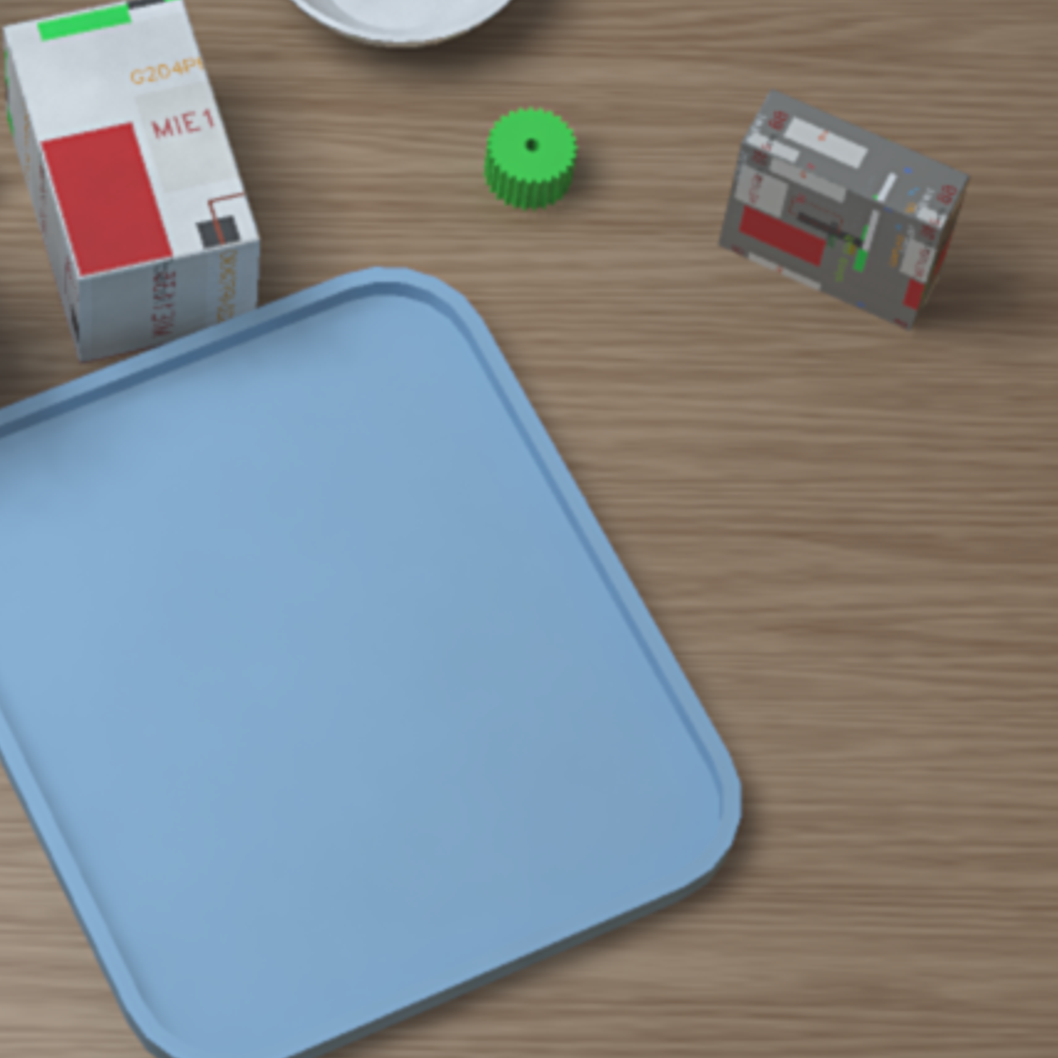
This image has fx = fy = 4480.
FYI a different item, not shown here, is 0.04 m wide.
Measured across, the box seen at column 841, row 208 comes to 0.09 m.
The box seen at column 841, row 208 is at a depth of 1.79 m.
